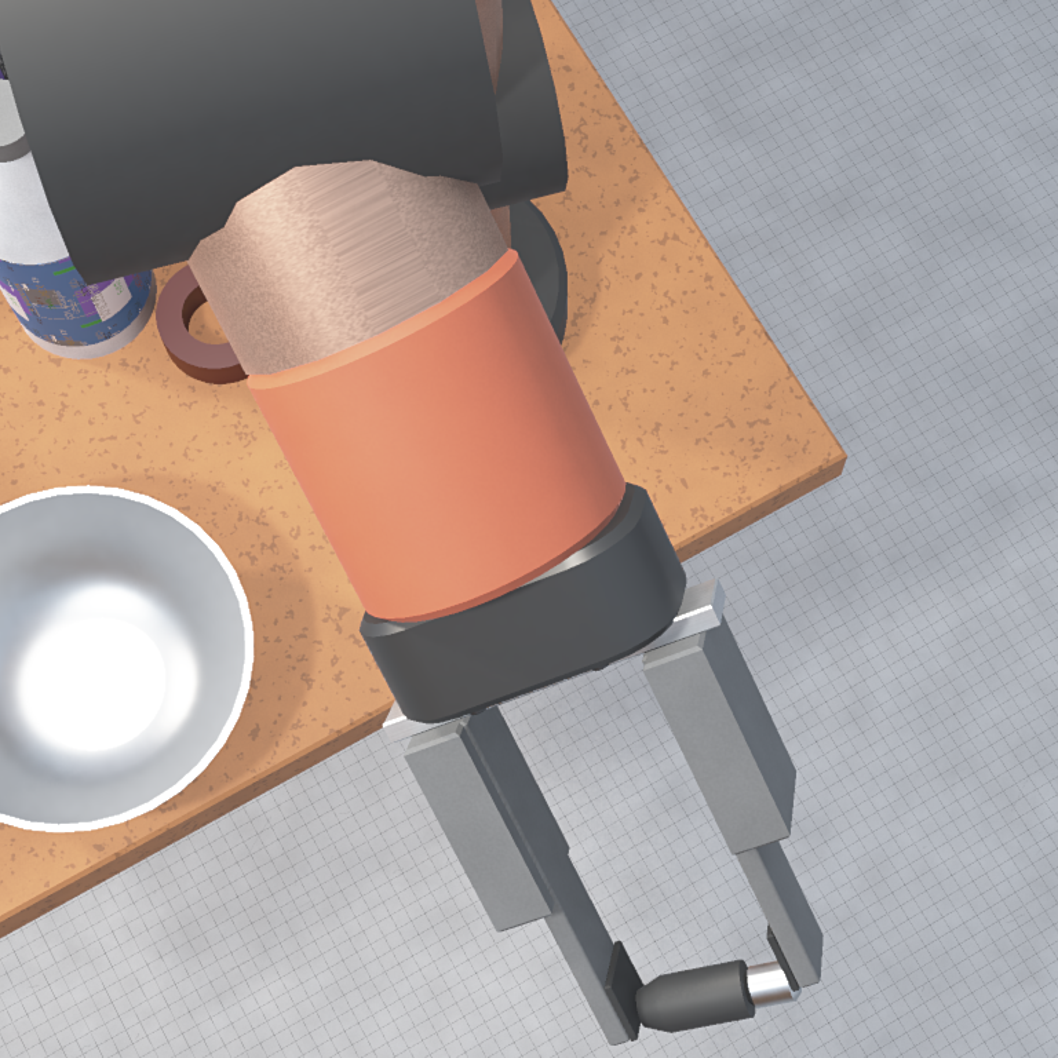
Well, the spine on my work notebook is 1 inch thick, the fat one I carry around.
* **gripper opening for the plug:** 0.6 inches
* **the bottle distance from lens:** 35.8 inches
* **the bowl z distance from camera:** 38.4 inches
